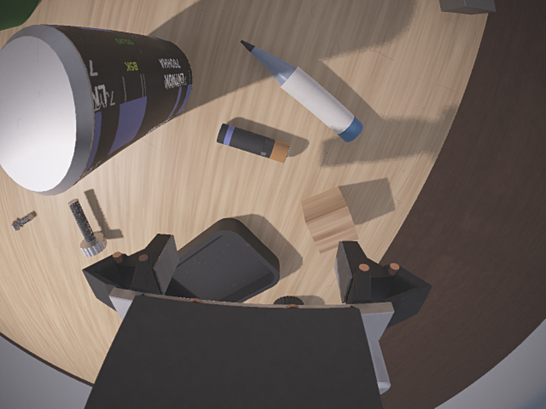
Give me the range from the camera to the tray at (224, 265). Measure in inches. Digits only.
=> 9.6
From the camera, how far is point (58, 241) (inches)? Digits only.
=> 9.5
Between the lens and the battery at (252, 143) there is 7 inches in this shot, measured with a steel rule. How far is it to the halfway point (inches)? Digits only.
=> 3.5
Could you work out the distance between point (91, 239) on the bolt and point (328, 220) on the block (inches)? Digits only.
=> 8.7
